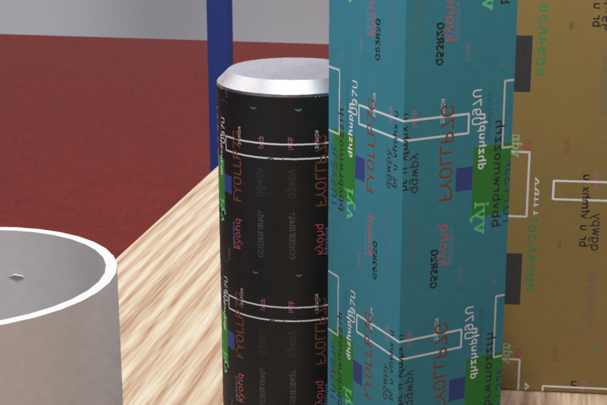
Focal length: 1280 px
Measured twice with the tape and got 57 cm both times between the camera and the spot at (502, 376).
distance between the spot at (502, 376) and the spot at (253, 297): 13 cm
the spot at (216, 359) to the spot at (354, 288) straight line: 16 cm
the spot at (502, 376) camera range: 57 cm
